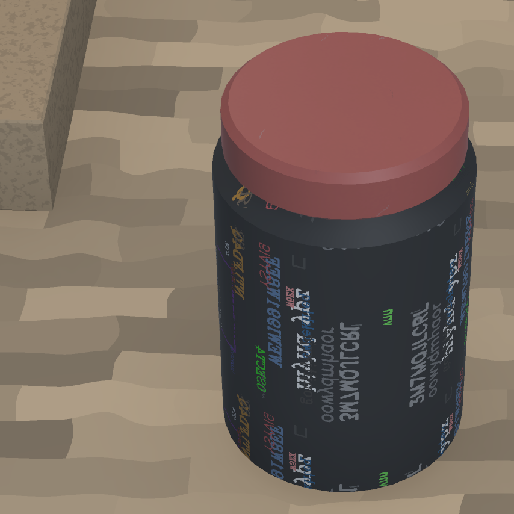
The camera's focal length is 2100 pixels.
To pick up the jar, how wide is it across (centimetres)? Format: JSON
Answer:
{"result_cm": 7}
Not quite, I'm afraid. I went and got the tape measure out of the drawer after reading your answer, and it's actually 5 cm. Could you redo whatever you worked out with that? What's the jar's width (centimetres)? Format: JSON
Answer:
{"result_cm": 5}
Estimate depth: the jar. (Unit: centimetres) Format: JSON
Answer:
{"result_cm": 39}
